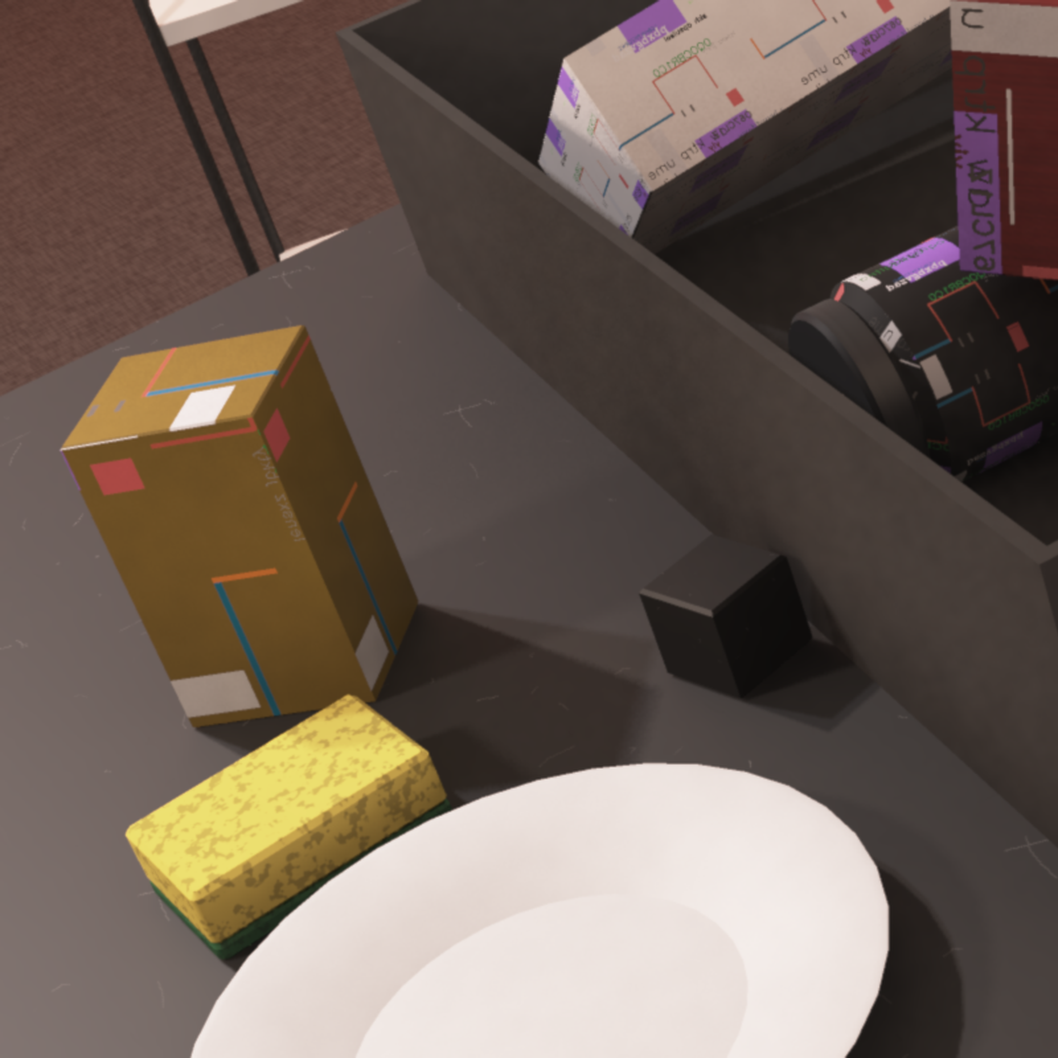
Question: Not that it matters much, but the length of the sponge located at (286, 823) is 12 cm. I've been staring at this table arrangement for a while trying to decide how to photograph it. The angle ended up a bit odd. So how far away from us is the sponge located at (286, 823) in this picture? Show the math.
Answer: True size ≈ 12.0 cm, as given
Edge pixels: (164, 902), (414, 742)
Size in pixels = √((414 − 164)² + (902 − 742)²) = 297 px
Focal length ≈ 2780 px
Depth = focal length × true size ÷ size in pixels = 2780 × 12.0 ÷ 297 = 112.3 cm
